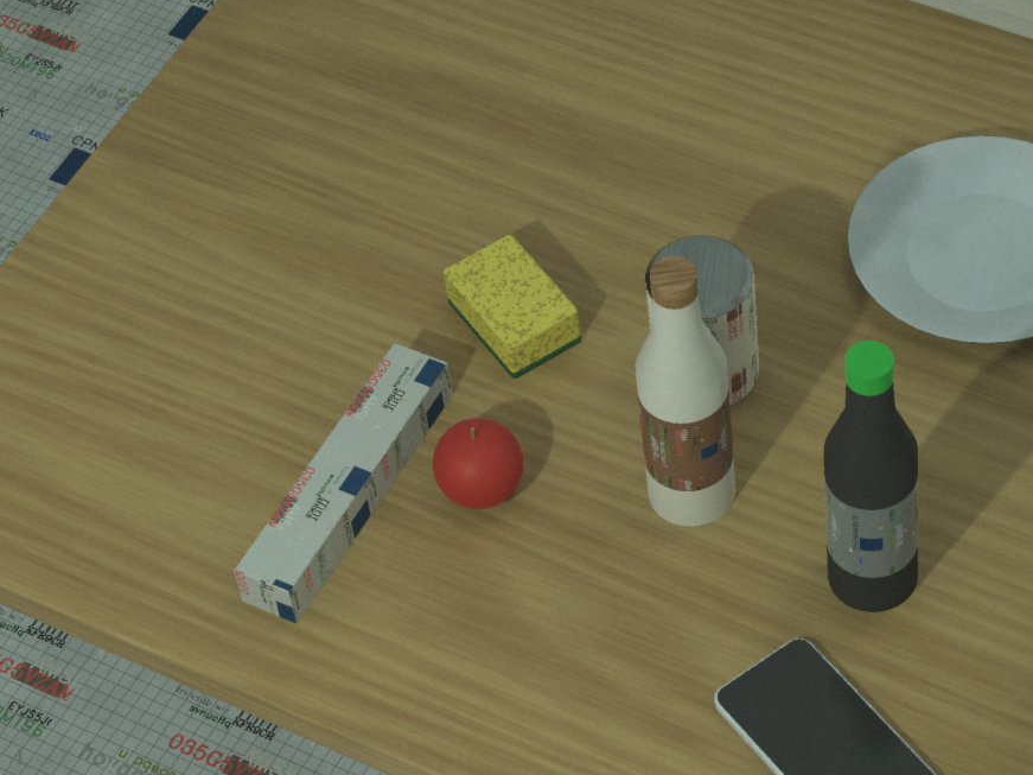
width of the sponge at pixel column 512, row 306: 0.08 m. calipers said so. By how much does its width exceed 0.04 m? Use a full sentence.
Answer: That comes to 0.04 m.
